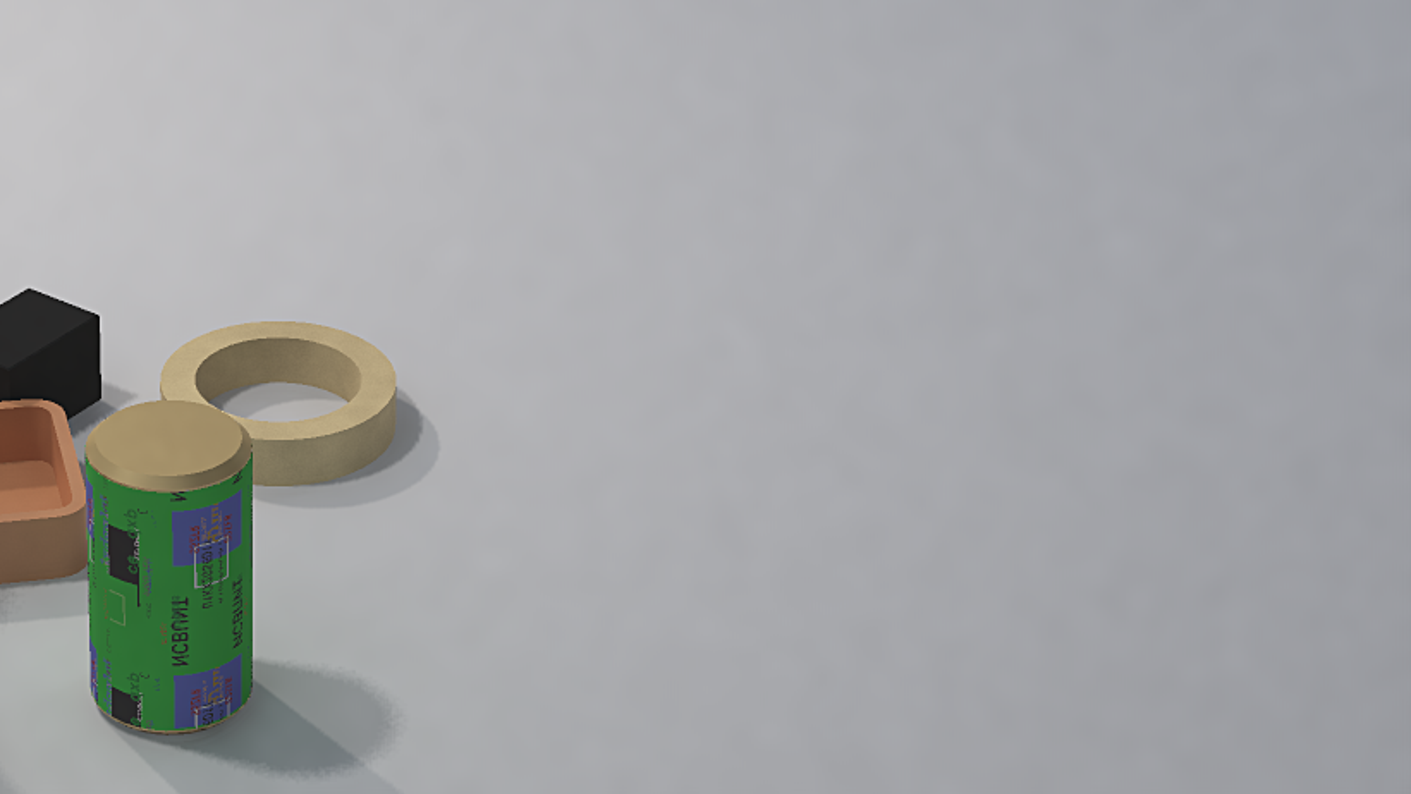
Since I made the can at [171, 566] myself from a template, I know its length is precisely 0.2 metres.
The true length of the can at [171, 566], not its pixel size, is 0.2 metres.
